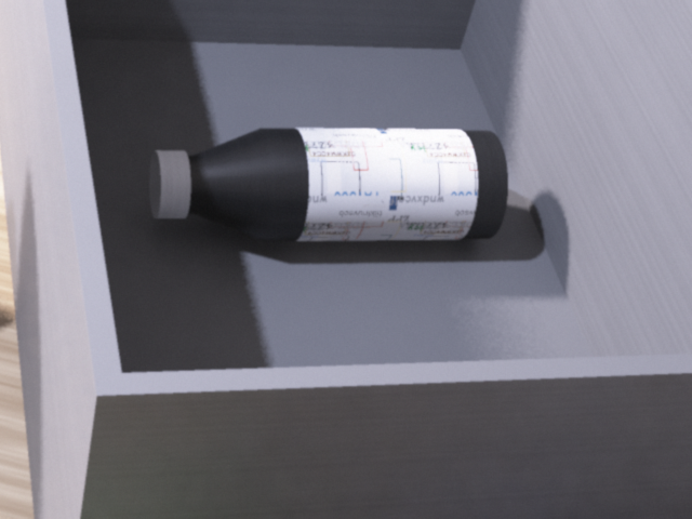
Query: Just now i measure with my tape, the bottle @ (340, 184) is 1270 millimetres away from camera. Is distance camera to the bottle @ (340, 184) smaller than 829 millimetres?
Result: no
